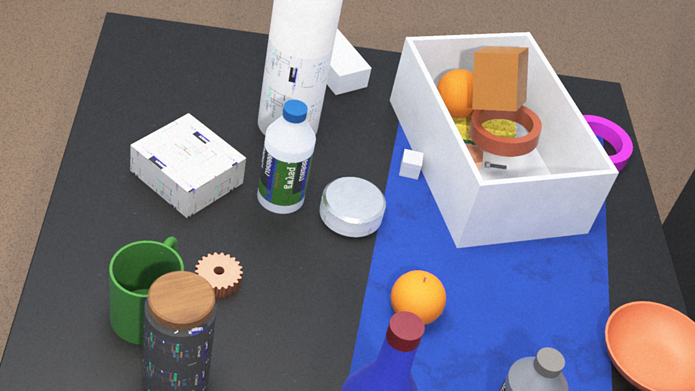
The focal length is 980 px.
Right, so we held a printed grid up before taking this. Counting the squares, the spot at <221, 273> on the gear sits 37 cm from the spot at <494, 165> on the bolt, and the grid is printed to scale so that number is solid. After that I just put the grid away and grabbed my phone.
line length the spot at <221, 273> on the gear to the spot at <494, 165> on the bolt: 37 cm
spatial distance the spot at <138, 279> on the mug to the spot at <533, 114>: 50 cm
